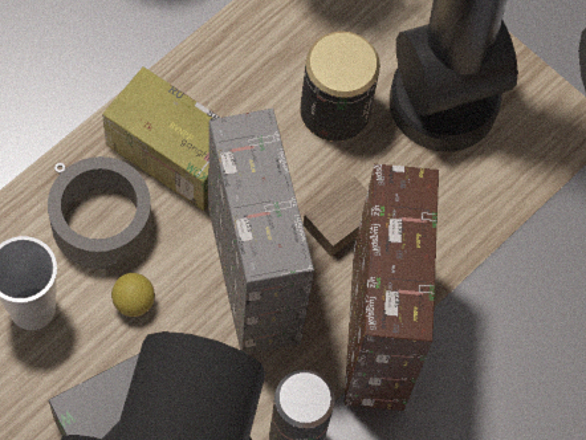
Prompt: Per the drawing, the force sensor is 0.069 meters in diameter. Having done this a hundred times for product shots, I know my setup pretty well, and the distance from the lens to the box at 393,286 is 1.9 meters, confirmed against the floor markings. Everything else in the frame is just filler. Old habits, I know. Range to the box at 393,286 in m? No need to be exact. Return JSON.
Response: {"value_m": 1.9}

